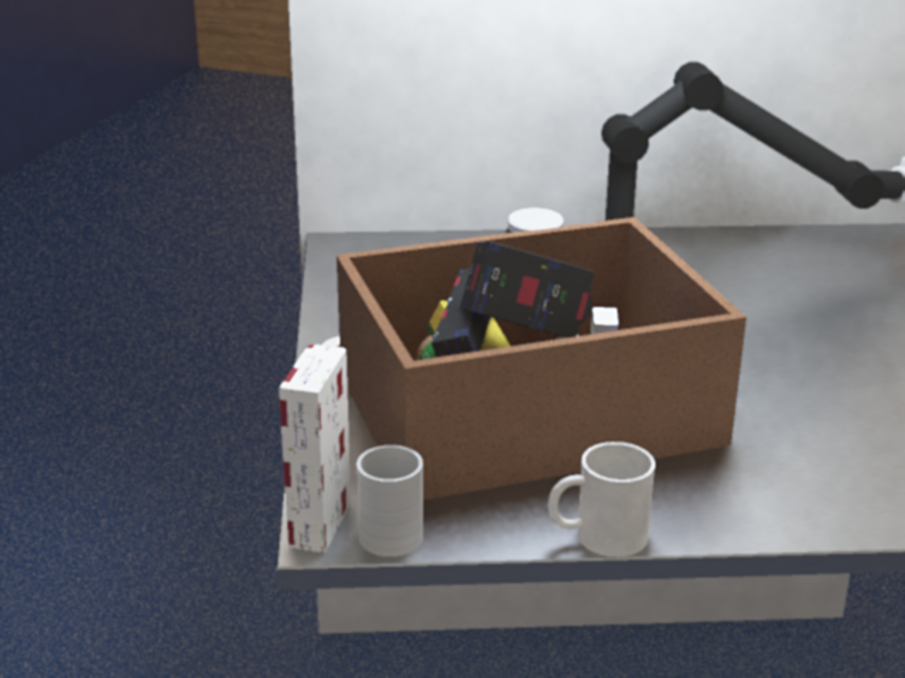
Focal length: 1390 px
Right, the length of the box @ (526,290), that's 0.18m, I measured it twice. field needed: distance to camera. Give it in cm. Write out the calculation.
Physical size = 18.0 cm (from the question)
Edge pixels: (470, 273), (584, 305)
Size in pixels = sqrt((584 - 470)^2 + (305 - 273)^2) = 118 px
Depth = focal length * physical size / size in pixels = 1390 * 18.0 / 118 = 212.0 cm
